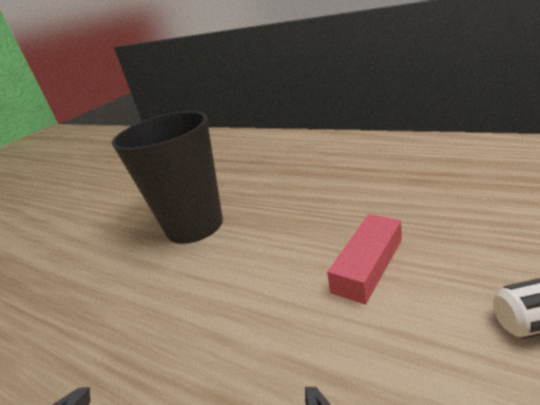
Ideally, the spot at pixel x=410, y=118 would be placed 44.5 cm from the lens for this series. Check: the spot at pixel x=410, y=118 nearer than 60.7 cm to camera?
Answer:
nope
